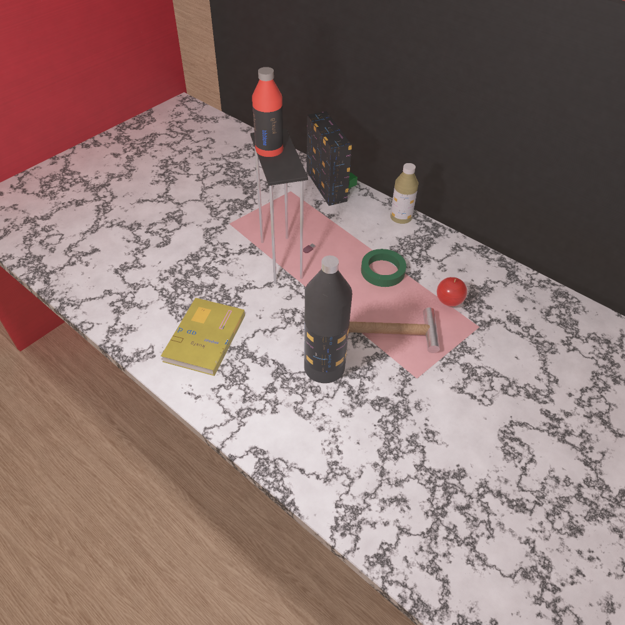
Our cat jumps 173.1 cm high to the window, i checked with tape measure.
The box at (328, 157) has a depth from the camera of 151.1 cm.
